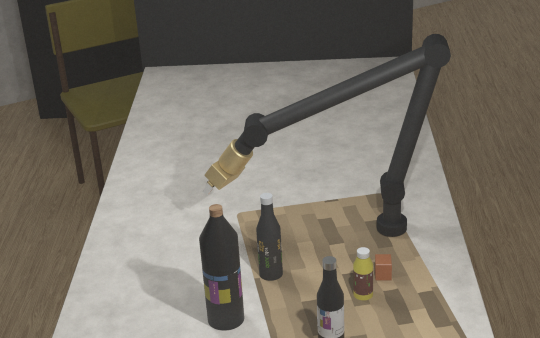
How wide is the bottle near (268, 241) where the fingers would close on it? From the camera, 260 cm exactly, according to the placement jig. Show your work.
Depth ≈ 260.0 cm (as stated)
Edges: (257, 237), (280, 236)
Apparent size = √((280 − 257)² + (237 − 236)²) = 23 px
Focal length ≈ 910 px
Physical size = depth × apparent size ÷ focal length = 260.0 × 23 ÷ 910 = 6.6 cm
